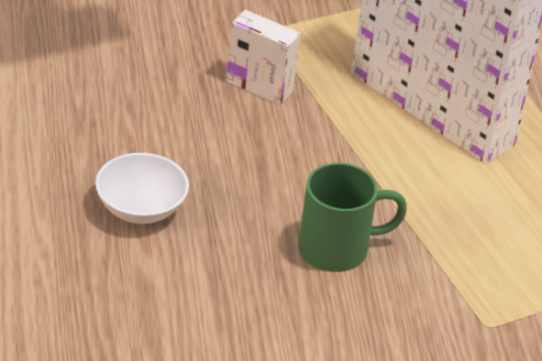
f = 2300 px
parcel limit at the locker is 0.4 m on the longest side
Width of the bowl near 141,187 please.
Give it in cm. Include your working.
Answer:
Depth: about 240.5 cm
Endpoints: (96, 188), (188, 188)
Apparent size = 188 - 96 = 92 px
Actual size = depth * apparent size / focal length = 240.5 * 92 / 2300 = 9.6 cm
